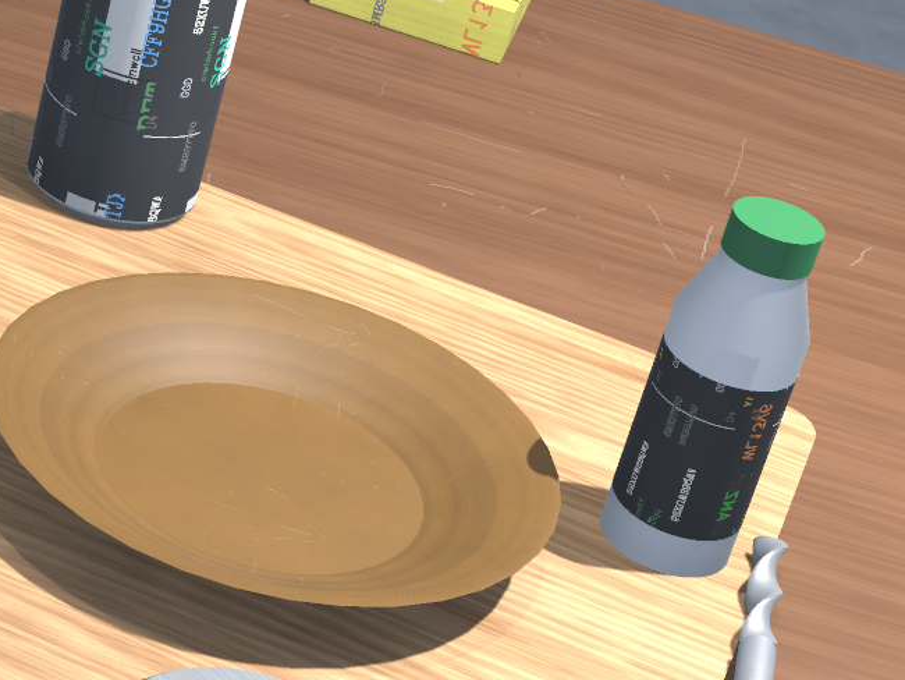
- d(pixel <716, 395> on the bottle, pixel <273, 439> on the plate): 14.7 centimeters
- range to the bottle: 88.8 centimeters
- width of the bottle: 4.4 centimeters
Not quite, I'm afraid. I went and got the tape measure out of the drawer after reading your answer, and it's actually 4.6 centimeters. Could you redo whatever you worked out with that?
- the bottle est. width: 4.6 centimeters
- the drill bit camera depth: 92.3 centimeters
